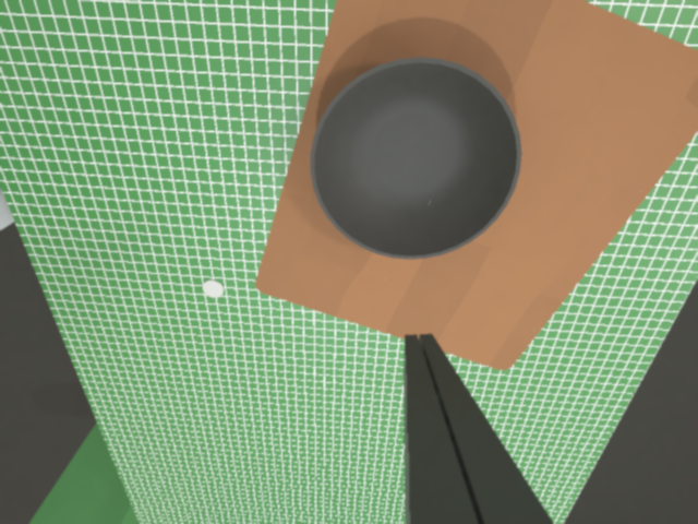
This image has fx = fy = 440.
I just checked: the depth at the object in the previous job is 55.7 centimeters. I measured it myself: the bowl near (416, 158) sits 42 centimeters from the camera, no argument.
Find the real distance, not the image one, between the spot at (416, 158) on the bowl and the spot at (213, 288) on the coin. ~28 centimeters
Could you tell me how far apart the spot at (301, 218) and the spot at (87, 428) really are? ~277.3 centimeters
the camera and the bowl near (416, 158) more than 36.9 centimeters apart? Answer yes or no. Yes
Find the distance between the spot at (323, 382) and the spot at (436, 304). ~19.8 centimeters
